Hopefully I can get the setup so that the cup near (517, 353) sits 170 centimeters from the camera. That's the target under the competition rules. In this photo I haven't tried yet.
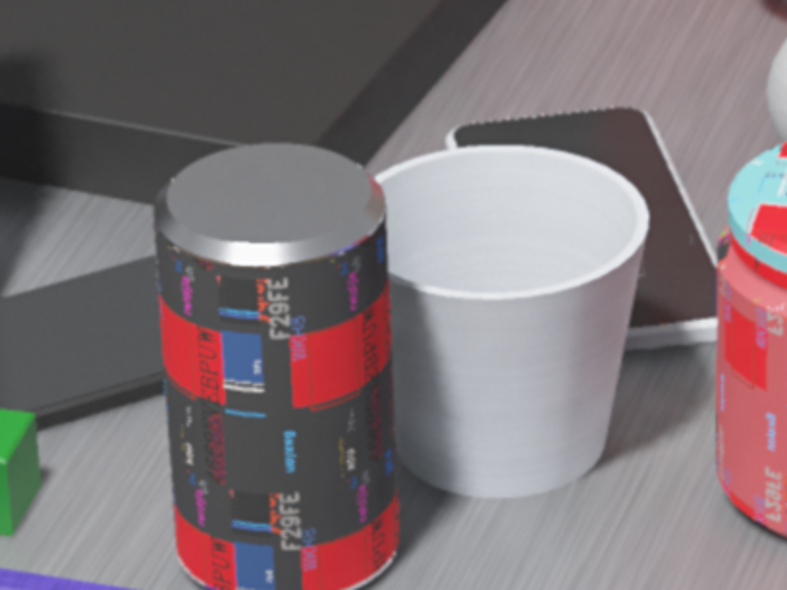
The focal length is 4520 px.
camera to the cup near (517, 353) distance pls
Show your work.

True size: about 7.2 cm
Opposite edges: (391, 329), (630, 312)
Apparent size = sqrt((630 - 391)^2 + (329 - 312)^2) = 240 px
Depth = focal length * true size / apparent size = 4520 * 7.2 / 240 = 135.6 cm
